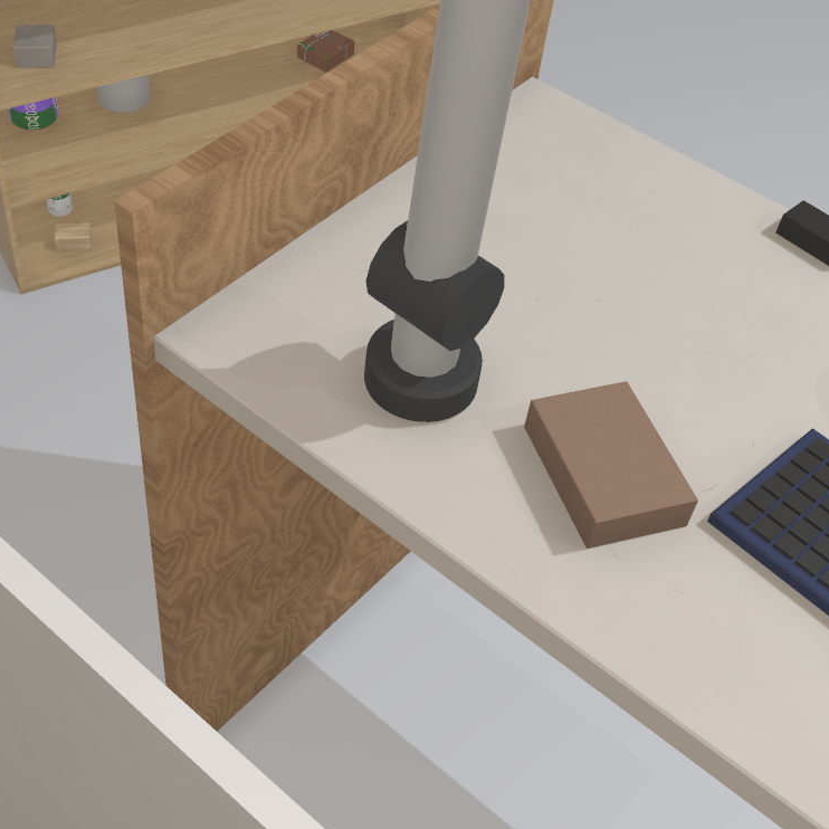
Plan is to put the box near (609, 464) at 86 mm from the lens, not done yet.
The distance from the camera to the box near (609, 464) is 923 mm.
